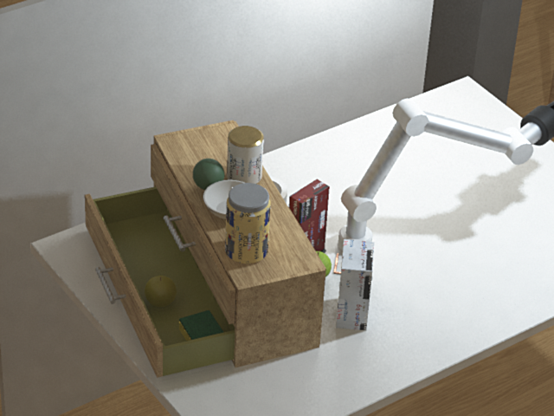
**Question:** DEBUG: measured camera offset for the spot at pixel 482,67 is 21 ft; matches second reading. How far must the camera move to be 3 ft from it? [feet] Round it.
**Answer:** 18 ft

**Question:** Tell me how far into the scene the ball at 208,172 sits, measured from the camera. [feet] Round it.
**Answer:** approx. 15 ft

